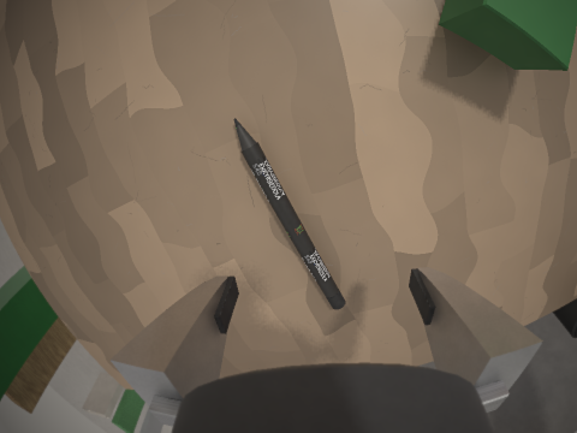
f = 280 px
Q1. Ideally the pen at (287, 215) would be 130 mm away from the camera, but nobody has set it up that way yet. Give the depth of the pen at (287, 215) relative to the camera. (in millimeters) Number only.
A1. 150

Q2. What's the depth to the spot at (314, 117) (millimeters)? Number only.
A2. 136

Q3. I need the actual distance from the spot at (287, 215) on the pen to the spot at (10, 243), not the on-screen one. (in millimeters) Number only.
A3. 2341

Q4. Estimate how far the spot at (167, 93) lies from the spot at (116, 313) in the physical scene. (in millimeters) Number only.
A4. 202

